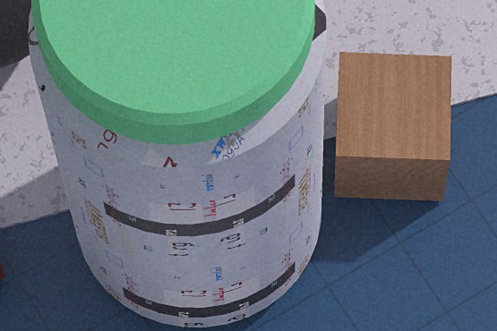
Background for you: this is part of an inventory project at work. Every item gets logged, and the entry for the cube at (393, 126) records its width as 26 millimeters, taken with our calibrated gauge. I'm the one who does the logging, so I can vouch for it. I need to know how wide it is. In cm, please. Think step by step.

Actual size = 2.6 cm (given)
There's nothing to calculate: the width is 2.6 cm.
